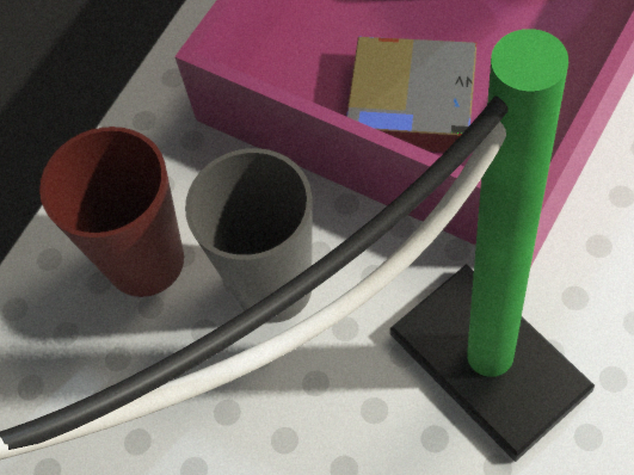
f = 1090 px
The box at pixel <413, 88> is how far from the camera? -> 745 mm.
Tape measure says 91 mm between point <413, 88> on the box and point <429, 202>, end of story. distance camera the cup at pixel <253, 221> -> The camera is 691 mm from the cup at pixel <253, 221>.
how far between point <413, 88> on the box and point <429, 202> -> It's 91 mm, as stated.
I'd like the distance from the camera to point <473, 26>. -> The depth is 799 mm.
